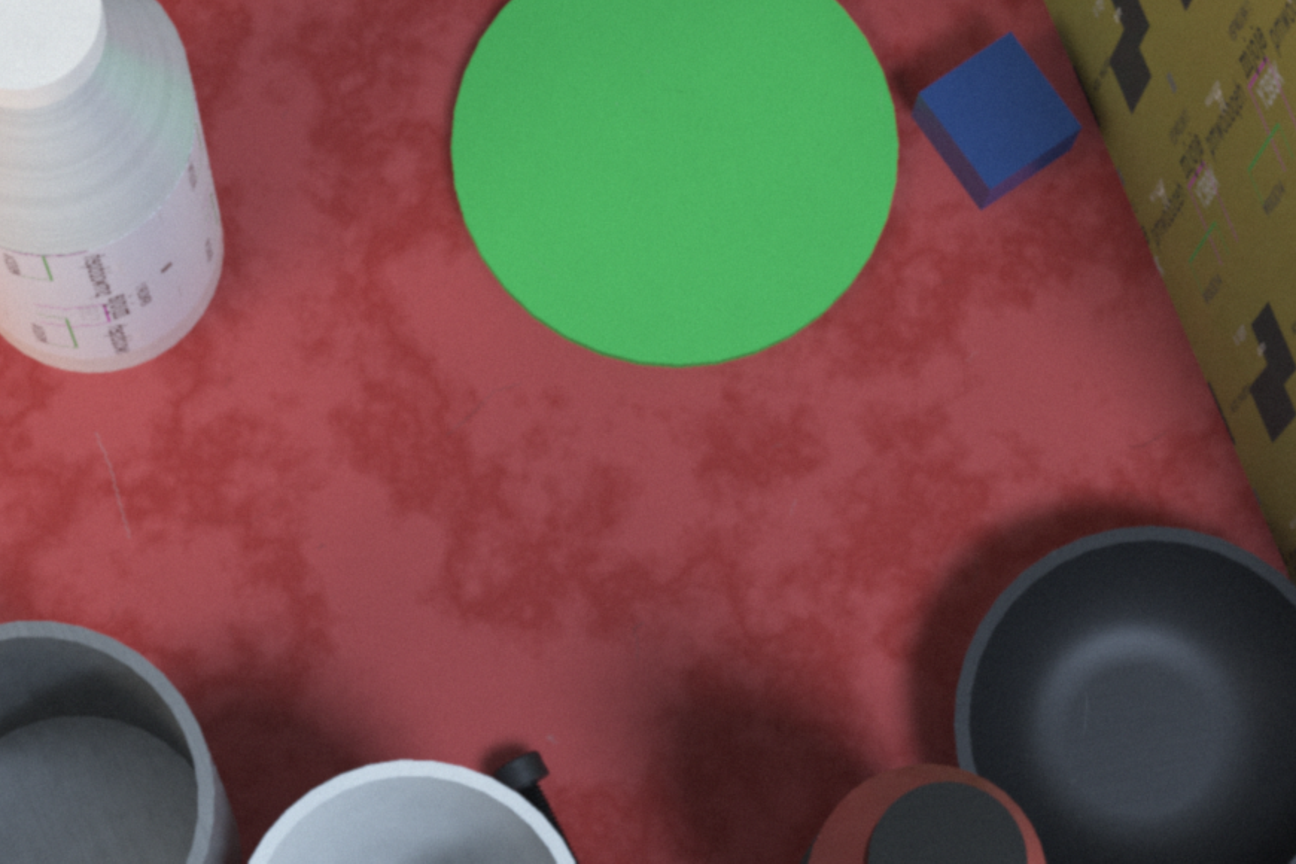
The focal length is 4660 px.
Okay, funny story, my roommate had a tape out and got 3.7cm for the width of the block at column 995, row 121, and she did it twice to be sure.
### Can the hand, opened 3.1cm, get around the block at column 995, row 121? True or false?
false

